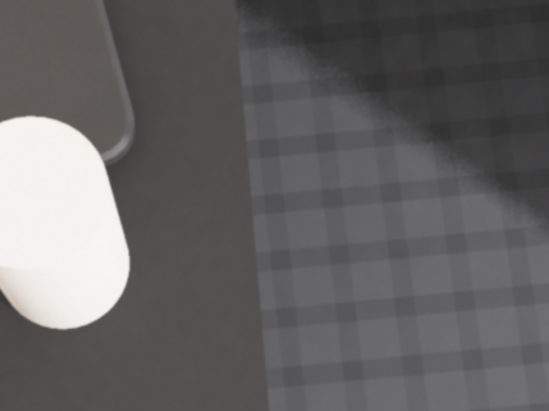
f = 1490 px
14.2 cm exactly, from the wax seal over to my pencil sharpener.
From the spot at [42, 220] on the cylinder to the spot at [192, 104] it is 8.8 cm.
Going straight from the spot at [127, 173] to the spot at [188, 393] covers 5.9 cm.
